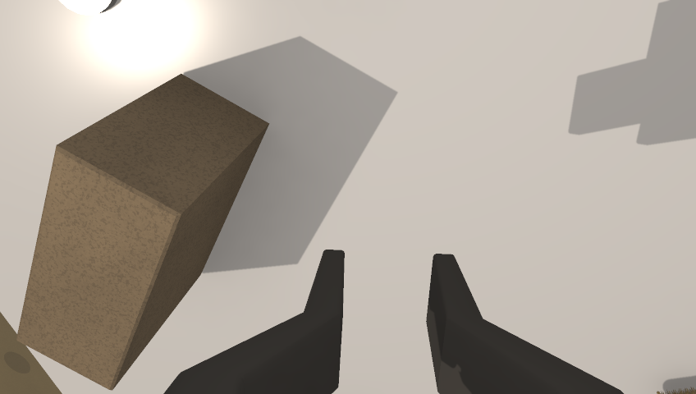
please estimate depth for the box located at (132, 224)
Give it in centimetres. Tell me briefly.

13 centimeters from the camera.

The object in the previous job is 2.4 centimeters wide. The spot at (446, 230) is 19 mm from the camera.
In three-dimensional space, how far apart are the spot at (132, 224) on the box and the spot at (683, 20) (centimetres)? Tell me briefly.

Straight line: 15 centimeters.

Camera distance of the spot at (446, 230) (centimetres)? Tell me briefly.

19 mm can't be right. It looks like about 19 centimeters.

